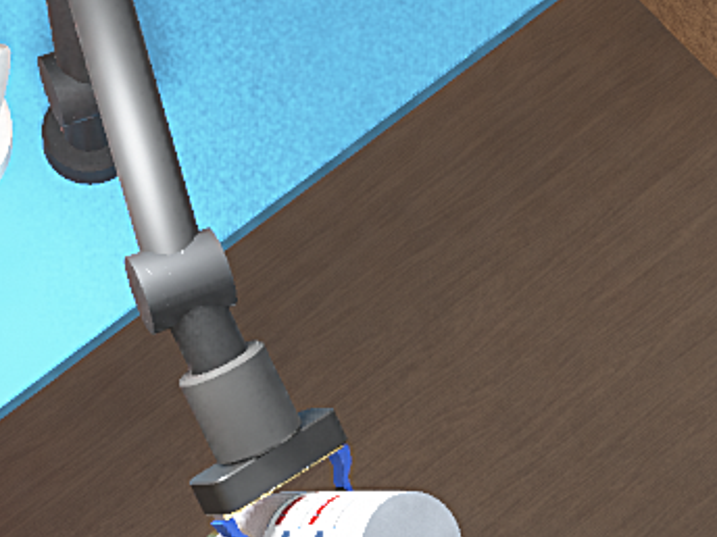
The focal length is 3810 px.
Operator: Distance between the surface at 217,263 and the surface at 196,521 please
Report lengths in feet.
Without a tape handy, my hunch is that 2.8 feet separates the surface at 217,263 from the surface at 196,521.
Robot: ~3.9 feet.
